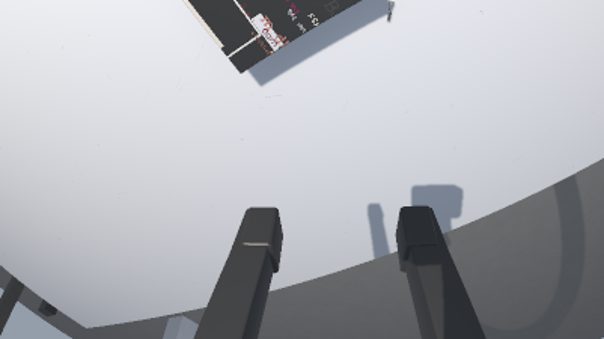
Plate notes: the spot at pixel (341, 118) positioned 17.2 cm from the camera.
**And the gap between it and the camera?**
The spot at pixel (341, 118) is at a depth of 17.2 cm.

